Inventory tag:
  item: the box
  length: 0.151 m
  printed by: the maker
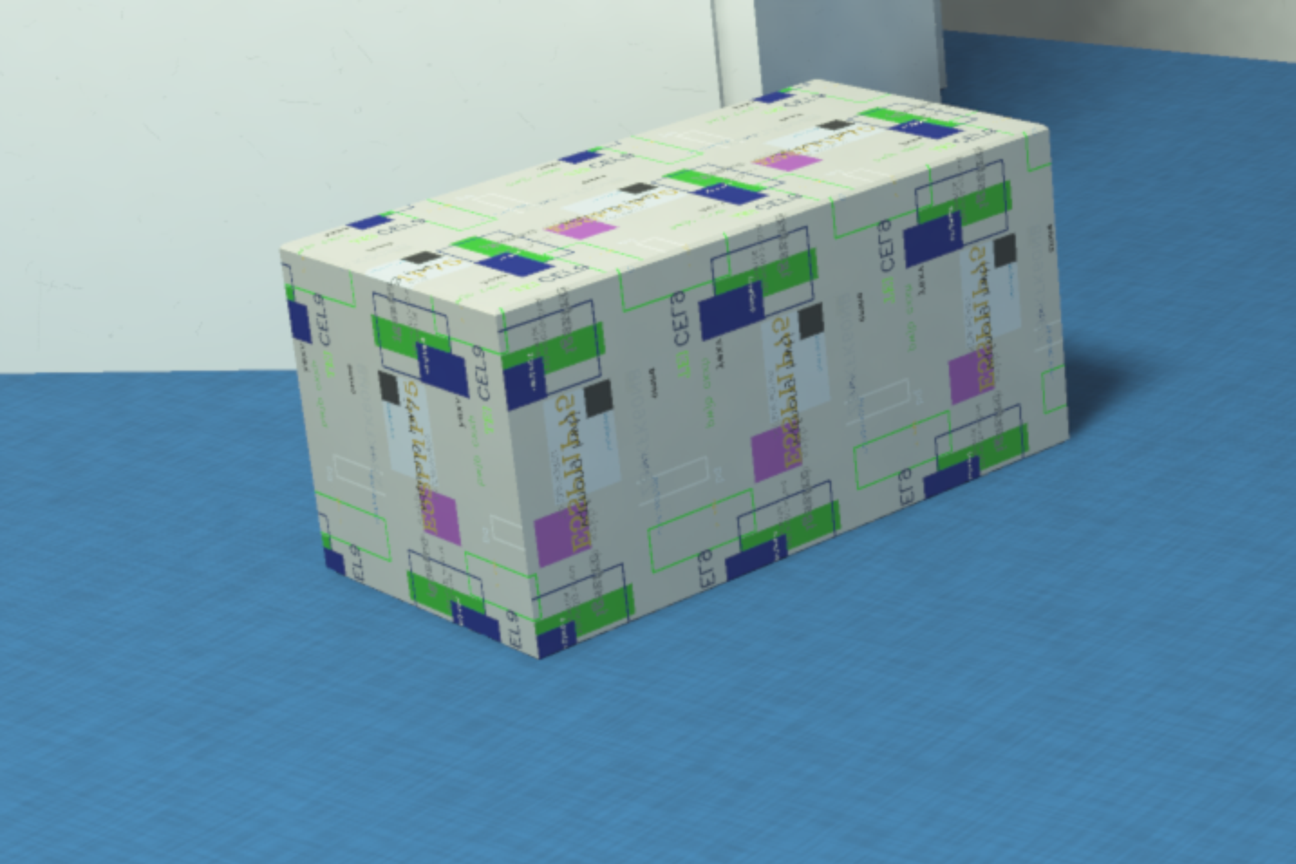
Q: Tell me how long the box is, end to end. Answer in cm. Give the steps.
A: True size ≈ 15.1 cm, as given
No estimate is needed, so the answer is 15.1 cm.
